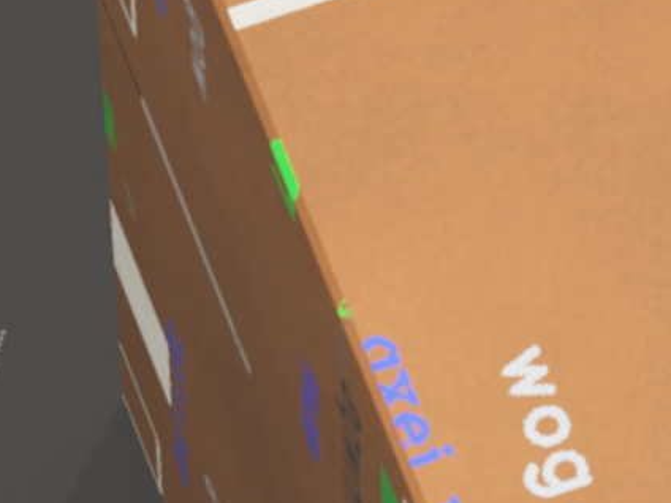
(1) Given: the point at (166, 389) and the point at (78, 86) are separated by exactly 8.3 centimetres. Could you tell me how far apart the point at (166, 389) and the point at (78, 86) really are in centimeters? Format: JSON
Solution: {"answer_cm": 8.3}
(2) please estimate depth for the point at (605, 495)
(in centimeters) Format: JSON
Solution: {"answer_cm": 102.7}
